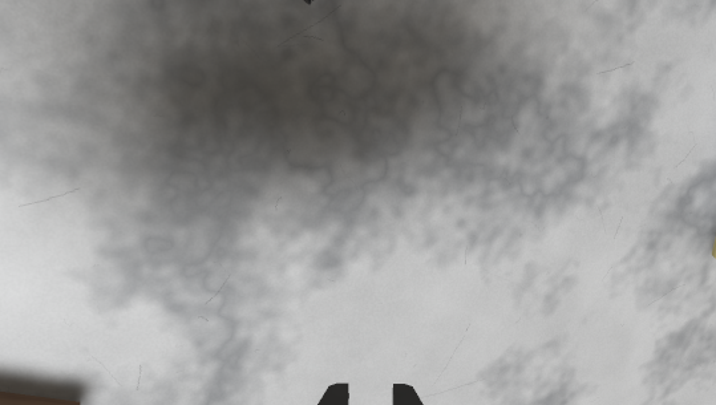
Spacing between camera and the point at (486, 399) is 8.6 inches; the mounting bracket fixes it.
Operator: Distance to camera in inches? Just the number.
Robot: 8.6
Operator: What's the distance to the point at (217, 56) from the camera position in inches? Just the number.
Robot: 5.9
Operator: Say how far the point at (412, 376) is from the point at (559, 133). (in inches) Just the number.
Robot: 3.4
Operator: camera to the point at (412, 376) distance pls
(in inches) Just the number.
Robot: 8
